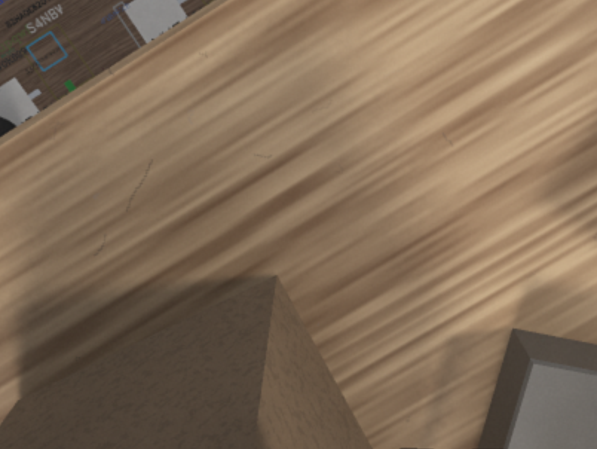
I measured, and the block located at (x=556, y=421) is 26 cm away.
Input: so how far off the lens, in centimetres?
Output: 26 cm.
